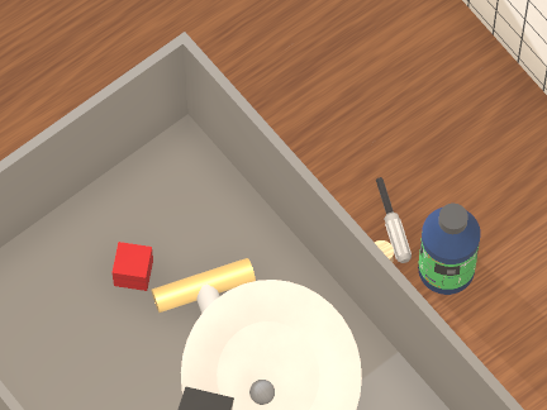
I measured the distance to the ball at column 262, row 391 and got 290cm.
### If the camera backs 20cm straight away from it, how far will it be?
Going by the figure you gave, it's 310cm.

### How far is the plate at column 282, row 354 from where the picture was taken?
Depth: 294cm.

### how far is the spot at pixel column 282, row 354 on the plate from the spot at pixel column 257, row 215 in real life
It comes to 20cm.

